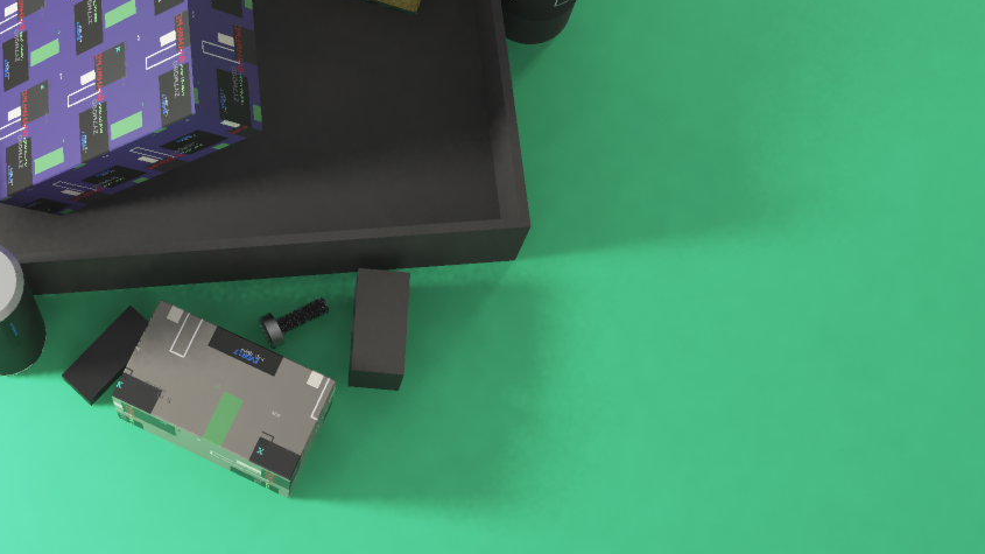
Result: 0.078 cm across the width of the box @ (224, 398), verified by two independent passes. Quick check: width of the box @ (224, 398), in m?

That 0.078 cm doesn't fit this picture. I'd estimate 0.078 metres.

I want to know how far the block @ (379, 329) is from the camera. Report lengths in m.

about 1.158 metres

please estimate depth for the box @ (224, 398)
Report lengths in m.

about 1.122 metres

